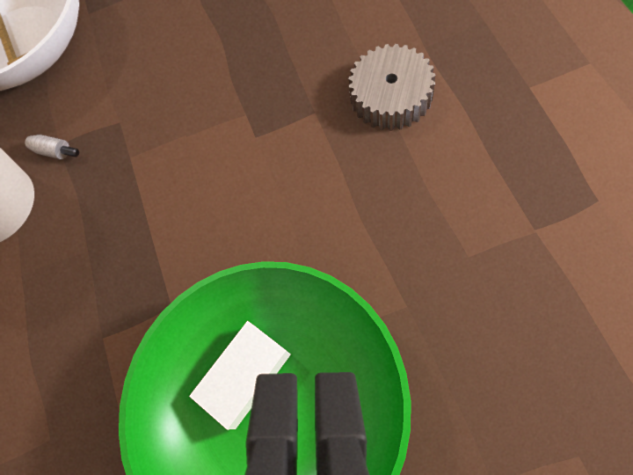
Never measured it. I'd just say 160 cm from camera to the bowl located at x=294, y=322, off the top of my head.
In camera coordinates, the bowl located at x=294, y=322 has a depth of 25 cm.
